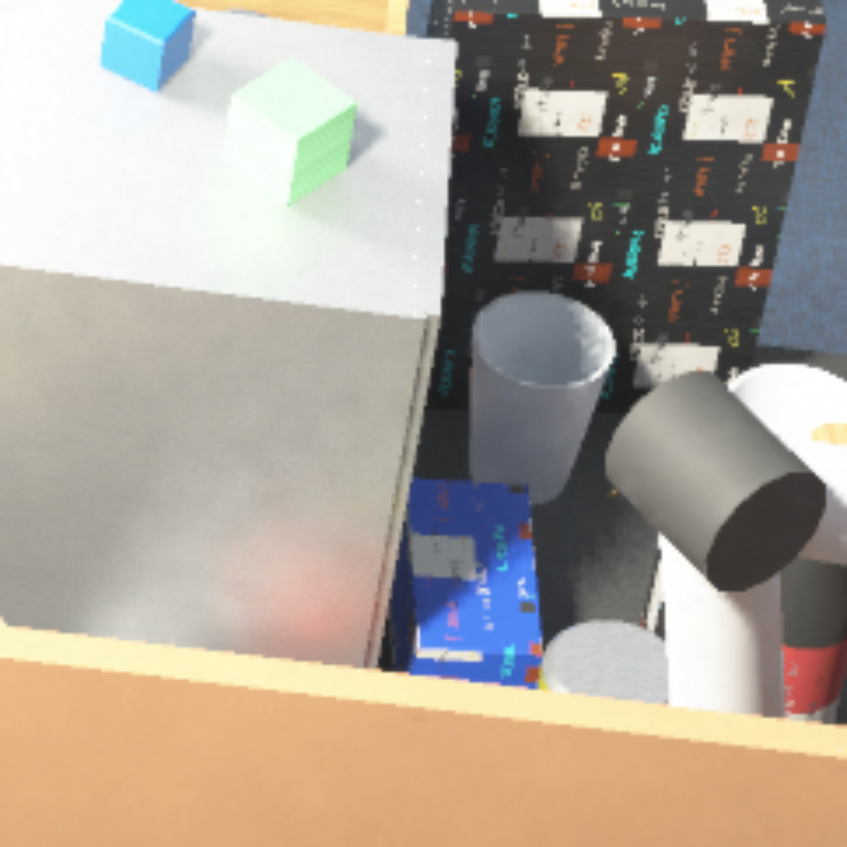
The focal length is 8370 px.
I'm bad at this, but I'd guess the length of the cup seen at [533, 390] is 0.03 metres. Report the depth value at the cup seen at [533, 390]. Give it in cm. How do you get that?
Physical size ~ 10.2 cm
Endpoints: (491, 480), (559, 299)
Size in pixels = sqrt((559 - 491)**2 + (480 - 299)**2) = 193 px
Distance = focal length * physical size / size in pixels = 8370 * 10.2 / 193 = 442.4 cm
